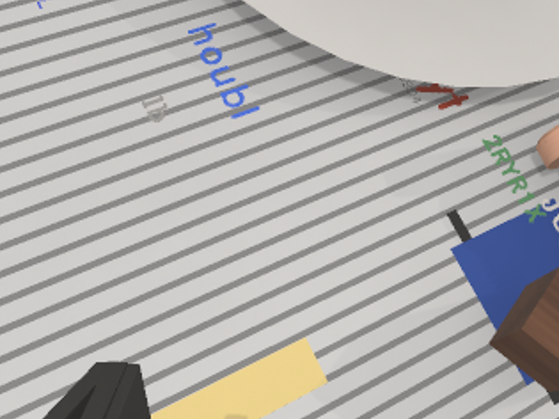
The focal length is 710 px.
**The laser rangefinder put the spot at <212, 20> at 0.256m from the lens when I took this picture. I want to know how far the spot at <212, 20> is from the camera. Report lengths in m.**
0.256

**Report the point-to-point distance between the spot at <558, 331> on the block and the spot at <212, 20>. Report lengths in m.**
0.157

